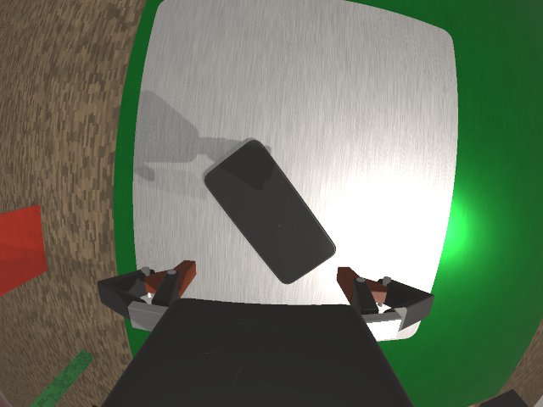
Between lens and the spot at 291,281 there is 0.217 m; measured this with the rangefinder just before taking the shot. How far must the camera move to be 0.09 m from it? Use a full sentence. That would be 0.127 m.
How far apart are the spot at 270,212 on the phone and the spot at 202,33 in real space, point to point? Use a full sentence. The vector from the spot at 270,212 on the phone to the spot at 202,33 has a length of 0.177 m.
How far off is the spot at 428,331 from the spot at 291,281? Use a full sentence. In the real scene, the spot at 291,281 and the spot at 428,331 are separated by 0.193 m, point to point.
